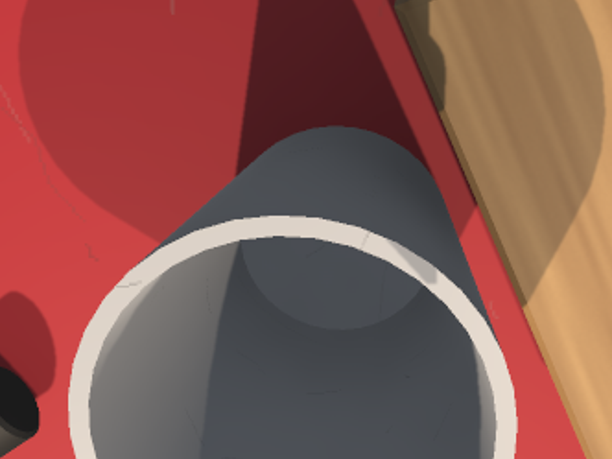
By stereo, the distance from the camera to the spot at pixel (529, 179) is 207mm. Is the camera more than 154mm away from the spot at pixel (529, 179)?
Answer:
yes
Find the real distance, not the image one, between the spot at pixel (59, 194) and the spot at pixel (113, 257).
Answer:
17mm
